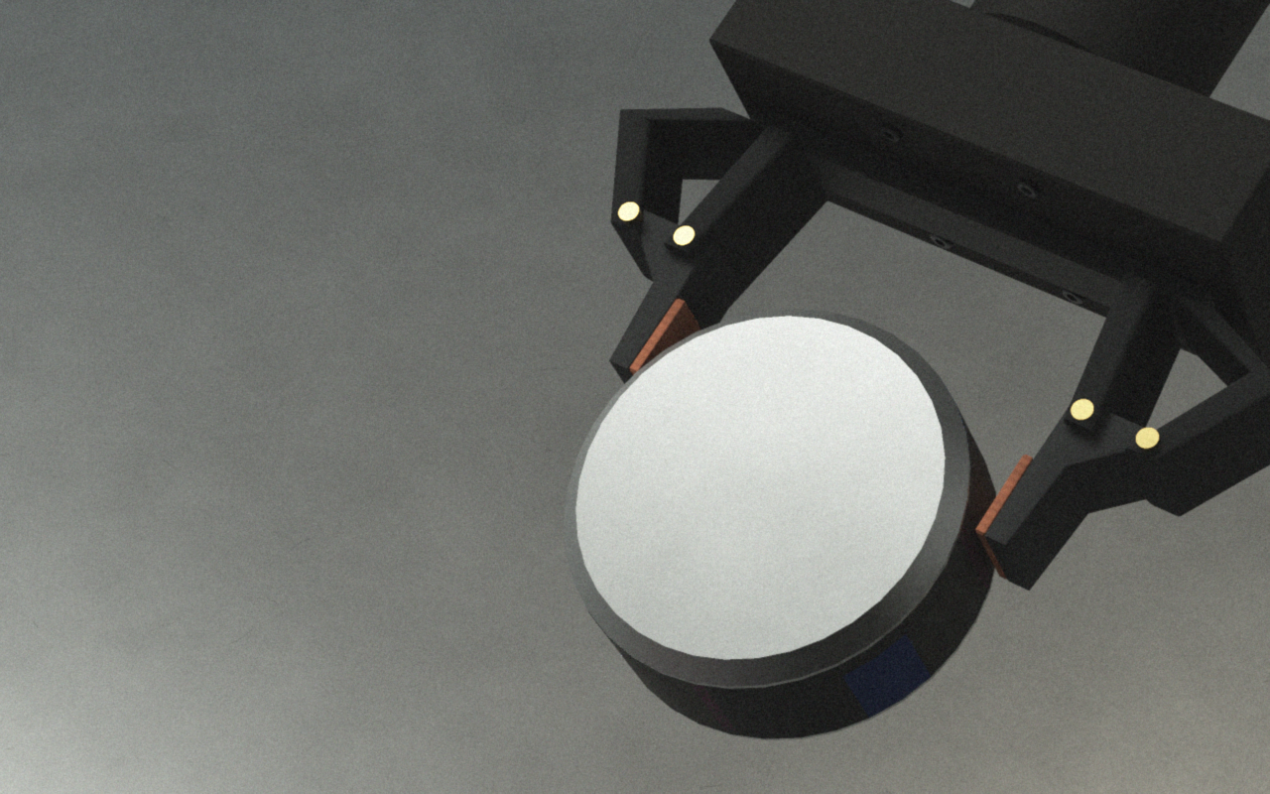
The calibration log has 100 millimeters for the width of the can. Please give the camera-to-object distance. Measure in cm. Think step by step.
Physical size ≈ 10.0 cm (as stated)
Opposite edges: (602, 629), (964, 422)
Size in pixels = √((964 − 602)² + (629 − 422)²) = 417 px
Focal length ≈ 3480 px
Depth = focal length × physical size ÷ size in pixels = 3480 × 10.0 ÷ 417 = 83.5 cm
